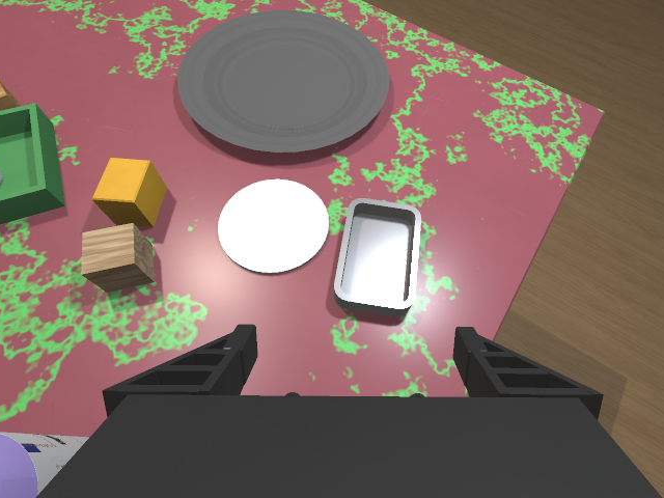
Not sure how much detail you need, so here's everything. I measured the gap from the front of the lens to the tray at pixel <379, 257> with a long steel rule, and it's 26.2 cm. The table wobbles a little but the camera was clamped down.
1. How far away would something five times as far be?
131 cm
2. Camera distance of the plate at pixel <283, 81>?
Approx. 34.1 cm
